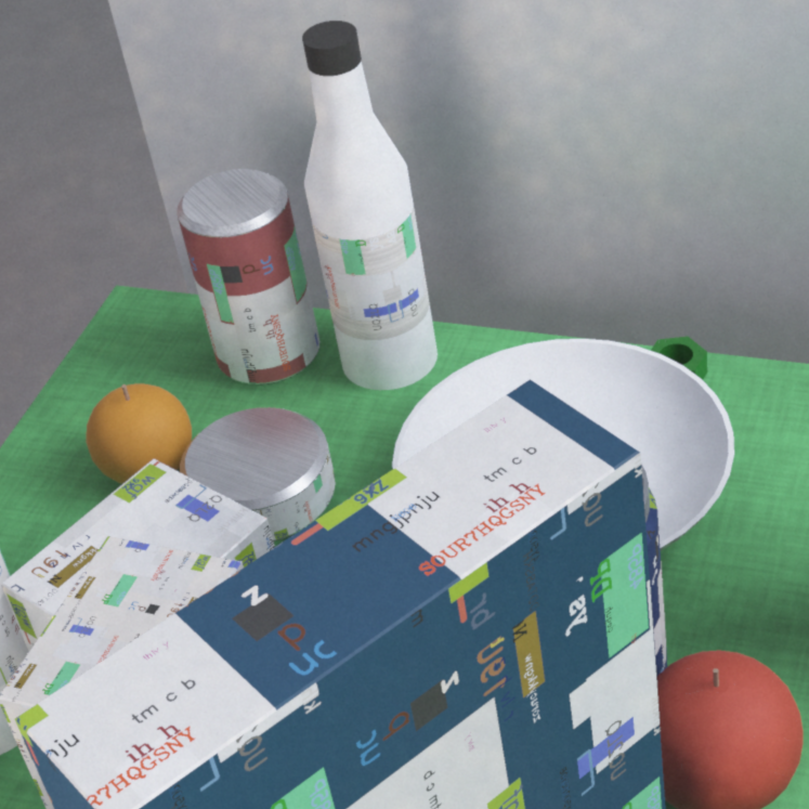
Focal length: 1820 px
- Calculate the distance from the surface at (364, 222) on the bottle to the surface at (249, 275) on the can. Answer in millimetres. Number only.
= 85
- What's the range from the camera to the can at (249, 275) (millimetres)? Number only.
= 1070
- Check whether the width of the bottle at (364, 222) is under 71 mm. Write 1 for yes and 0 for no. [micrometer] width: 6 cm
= 1
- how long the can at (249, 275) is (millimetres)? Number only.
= 136
